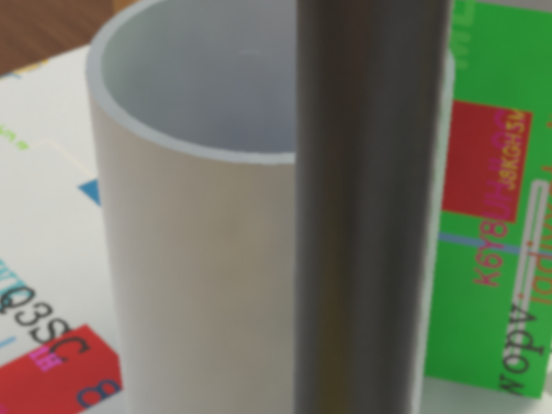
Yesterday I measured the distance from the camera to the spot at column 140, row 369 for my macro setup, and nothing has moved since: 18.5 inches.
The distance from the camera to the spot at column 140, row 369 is 18.5 inches.
